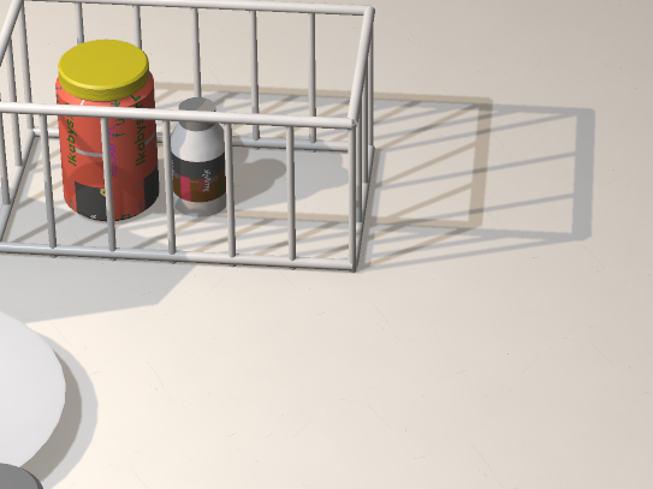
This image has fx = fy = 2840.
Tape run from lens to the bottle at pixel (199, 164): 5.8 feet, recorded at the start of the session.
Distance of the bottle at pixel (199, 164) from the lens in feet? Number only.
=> 5.8
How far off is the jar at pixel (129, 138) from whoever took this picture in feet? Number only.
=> 5.7
